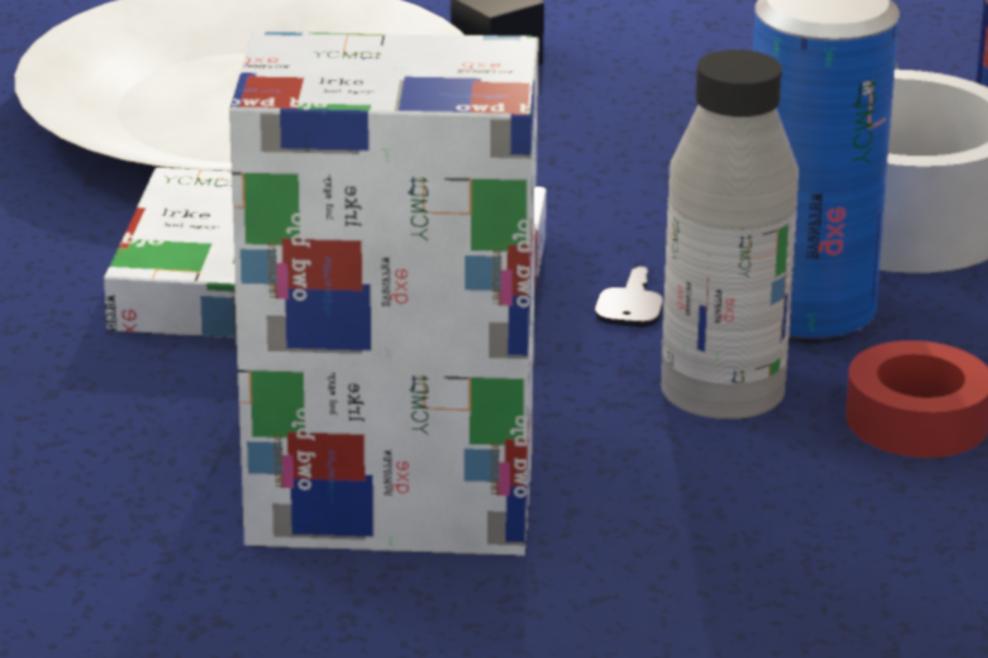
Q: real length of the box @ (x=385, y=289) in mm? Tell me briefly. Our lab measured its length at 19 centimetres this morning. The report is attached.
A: It's 190 mm long.
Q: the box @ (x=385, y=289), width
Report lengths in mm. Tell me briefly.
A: 105 mm
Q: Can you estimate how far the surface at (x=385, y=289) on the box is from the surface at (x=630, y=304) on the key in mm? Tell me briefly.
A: Straight line: 236 mm.
